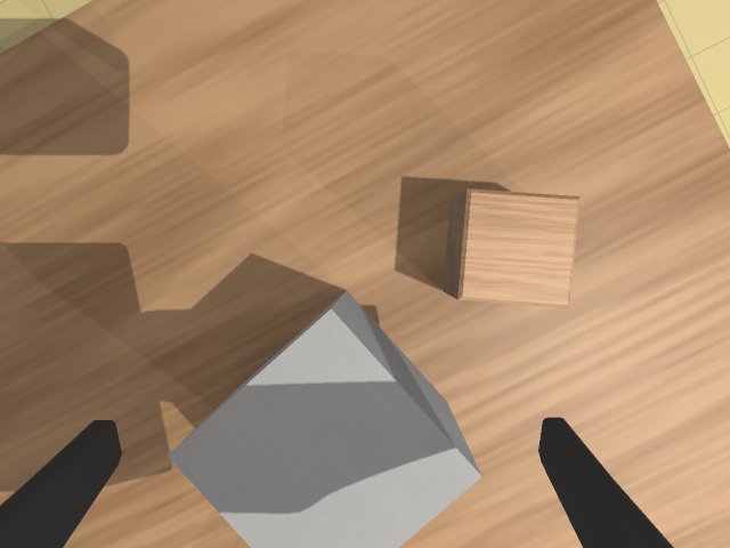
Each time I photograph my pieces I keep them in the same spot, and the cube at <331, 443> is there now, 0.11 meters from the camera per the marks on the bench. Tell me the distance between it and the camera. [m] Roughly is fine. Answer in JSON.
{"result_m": 0.11}

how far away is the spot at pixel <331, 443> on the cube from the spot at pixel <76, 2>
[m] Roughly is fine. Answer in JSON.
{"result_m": 0.18}

